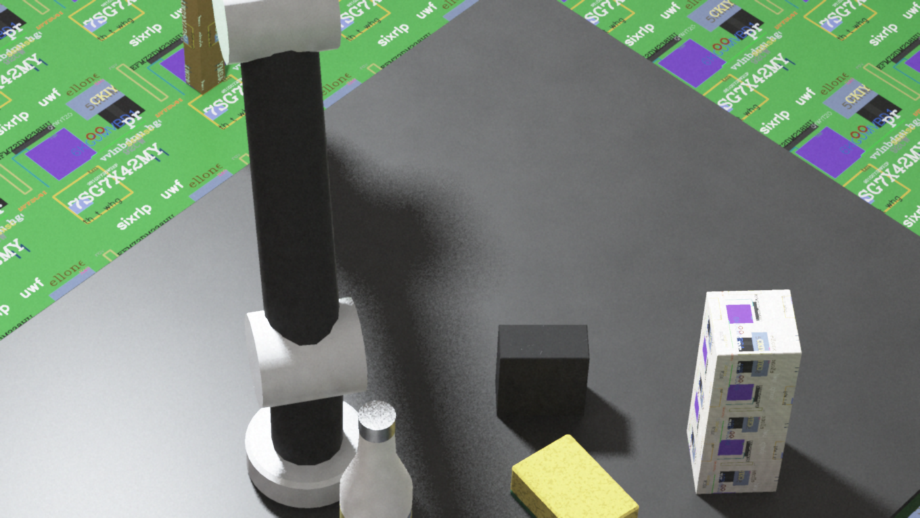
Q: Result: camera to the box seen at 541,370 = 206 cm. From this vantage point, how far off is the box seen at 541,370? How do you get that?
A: Distance from the camera = 206.0 cm (your figure)
Answer: 206.0 cm
